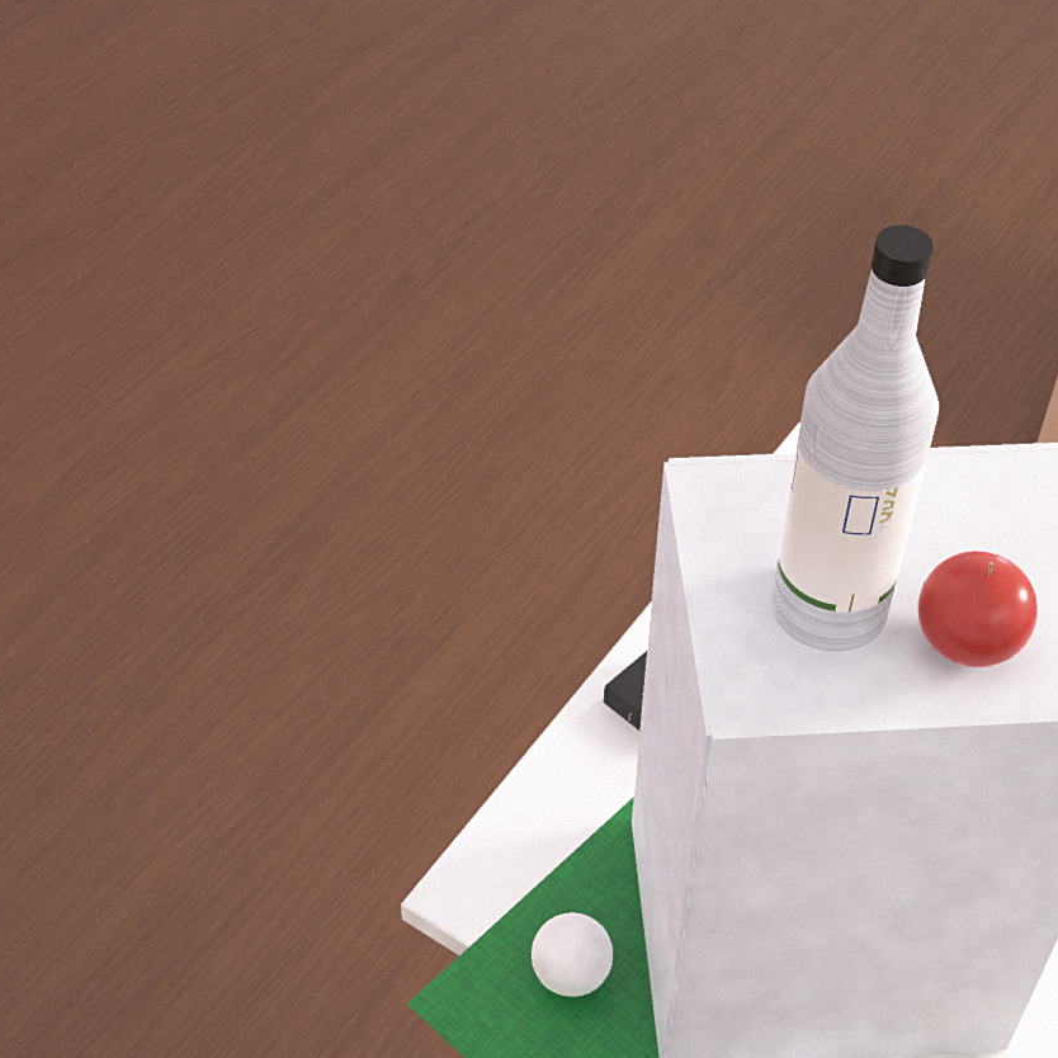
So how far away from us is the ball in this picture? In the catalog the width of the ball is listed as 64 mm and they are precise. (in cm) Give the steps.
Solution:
Actual size ≈ 6.4 cm (as stated)
Endpoints: (532, 955), (612, 955)
Size in pixels = 612 - 532 = 80 px
Focal length ≈ 1790 px
Depth = focal length · actual size / size in pixels = 1790 · 6.4 / 80 = 143.2 cm
